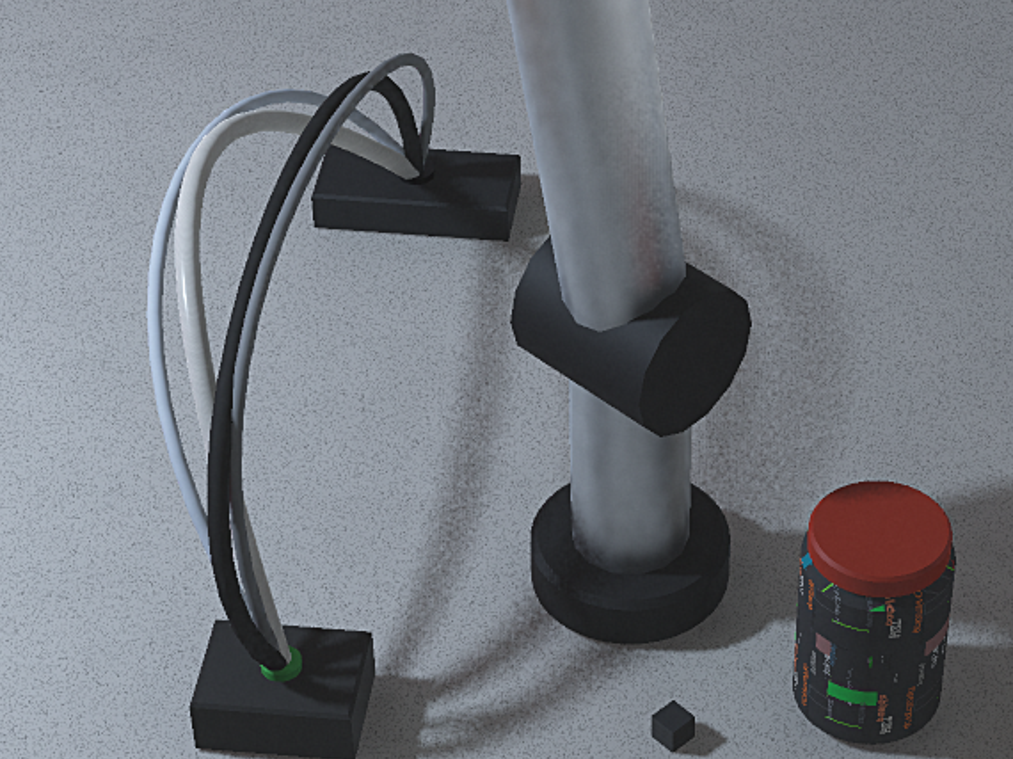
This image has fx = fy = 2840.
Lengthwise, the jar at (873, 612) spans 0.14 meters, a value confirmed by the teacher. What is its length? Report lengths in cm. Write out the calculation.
True span = 14.0 cm (given)
No estimate is needed, so the answer is 14.0 cm.
